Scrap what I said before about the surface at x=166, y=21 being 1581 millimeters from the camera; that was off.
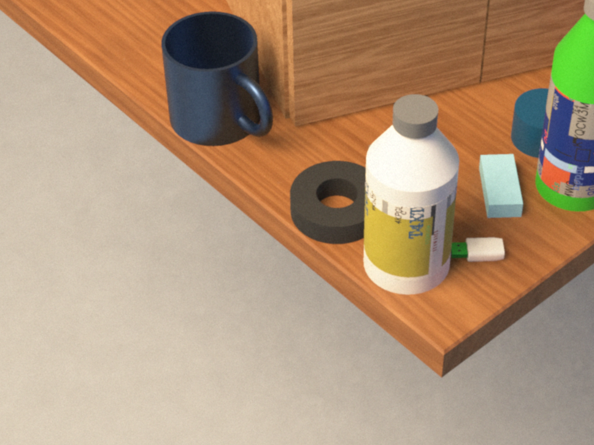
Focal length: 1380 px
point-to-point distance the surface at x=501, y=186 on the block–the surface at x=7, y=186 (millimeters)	1420
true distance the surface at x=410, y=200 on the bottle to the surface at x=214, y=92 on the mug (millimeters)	218
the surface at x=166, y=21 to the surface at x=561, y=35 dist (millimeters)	347
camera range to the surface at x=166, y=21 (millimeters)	1231
